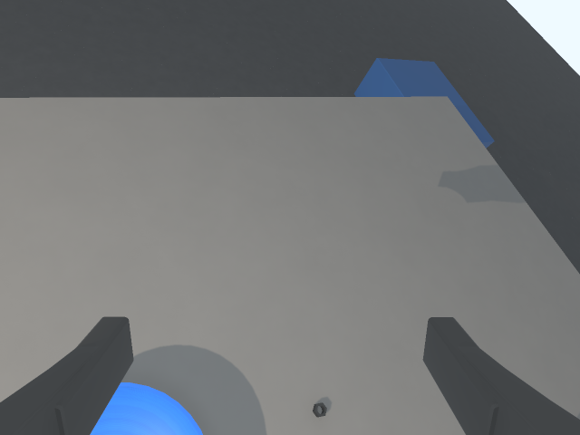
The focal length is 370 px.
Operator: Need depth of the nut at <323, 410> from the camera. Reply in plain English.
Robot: The camera is 39.9 centimeters from the nut at <323, 410>.
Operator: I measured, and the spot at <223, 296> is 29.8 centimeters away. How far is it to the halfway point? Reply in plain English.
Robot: It works out to 14.9 centimeters.
